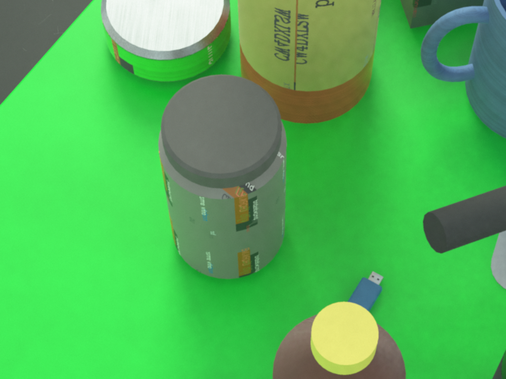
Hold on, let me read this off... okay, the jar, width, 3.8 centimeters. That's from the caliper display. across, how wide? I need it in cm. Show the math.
Physical size = 3.8 cm (your figure)
So the width is 3.8 cm.
